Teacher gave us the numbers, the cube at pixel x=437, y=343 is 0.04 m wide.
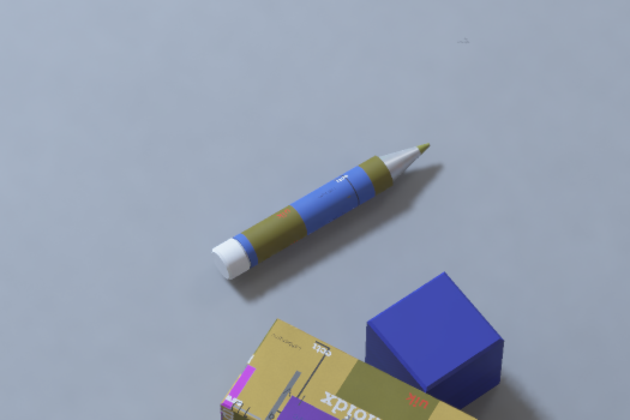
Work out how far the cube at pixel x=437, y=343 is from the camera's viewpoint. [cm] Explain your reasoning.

True span: about 4.0 cm (your figure)
Edges: (396, 377), (484, 318)
Span in pixels = sqrt((484 - 396)^2 + (377 - 318)^2) = 106 px
Focal length: about 3670 px
Depth = focal length * true span / span in pixels = 3670 * 4.0 / 106 = 138.5 cm
